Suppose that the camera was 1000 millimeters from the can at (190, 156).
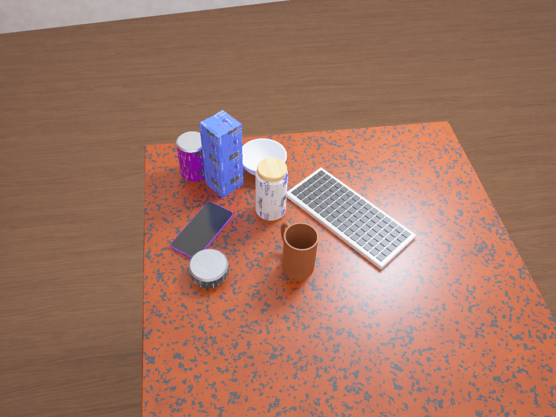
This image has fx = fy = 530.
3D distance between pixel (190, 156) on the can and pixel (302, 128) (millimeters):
1200
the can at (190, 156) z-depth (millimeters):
1000
